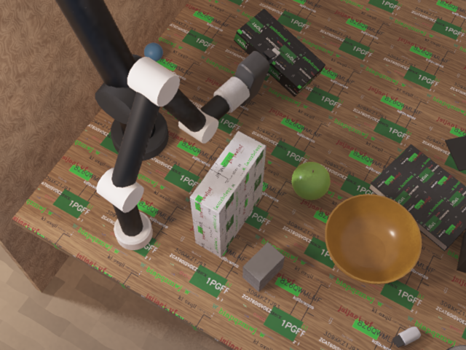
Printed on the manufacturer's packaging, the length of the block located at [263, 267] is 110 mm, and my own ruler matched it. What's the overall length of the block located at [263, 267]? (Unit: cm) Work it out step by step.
True span = 11.0 cm, as given
There's nothing to calculate: the length is 11.0 cm.
